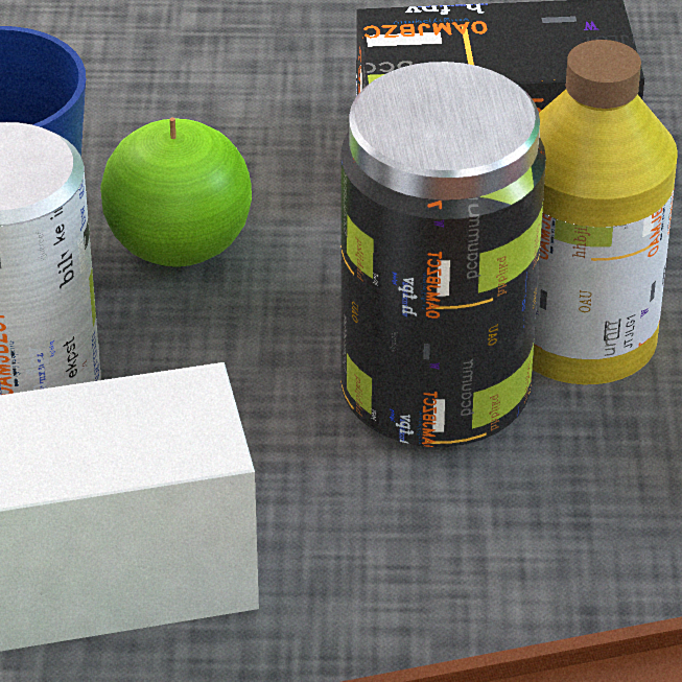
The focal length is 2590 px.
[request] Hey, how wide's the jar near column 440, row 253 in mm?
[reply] 81 millimetres.
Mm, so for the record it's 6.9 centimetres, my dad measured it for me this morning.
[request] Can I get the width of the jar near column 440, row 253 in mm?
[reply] 69 millimetres.
